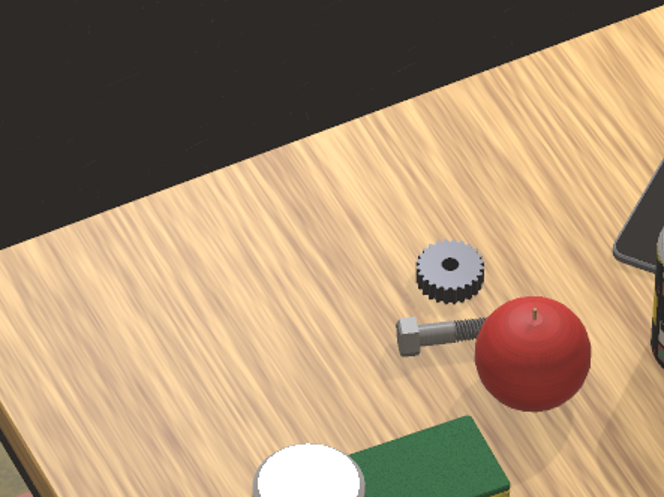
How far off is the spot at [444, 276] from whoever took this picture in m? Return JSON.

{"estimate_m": 3.62}

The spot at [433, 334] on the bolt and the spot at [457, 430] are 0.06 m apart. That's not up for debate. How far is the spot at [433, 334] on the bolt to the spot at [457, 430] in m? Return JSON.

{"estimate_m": 0.06}

